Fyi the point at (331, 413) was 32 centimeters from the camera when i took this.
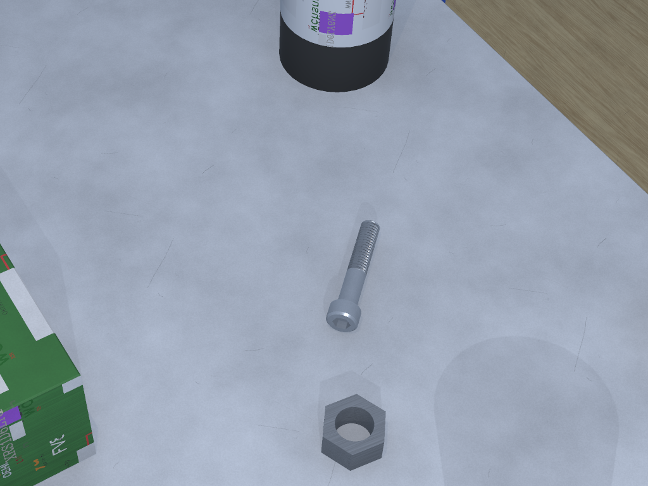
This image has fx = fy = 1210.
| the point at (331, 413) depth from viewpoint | 32 centimeters. |
